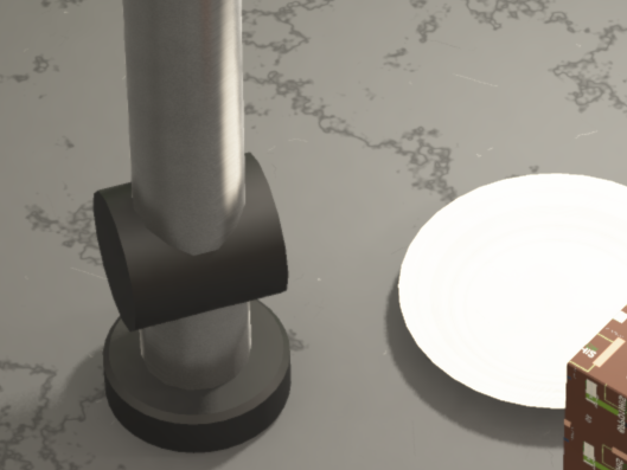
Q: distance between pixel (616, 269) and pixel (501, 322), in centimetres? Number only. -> 9
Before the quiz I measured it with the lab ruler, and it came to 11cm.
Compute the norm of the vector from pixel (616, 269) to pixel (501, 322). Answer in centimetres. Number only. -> 11
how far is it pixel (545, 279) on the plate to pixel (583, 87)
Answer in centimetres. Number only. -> 23
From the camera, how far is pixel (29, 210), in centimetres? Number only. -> 371
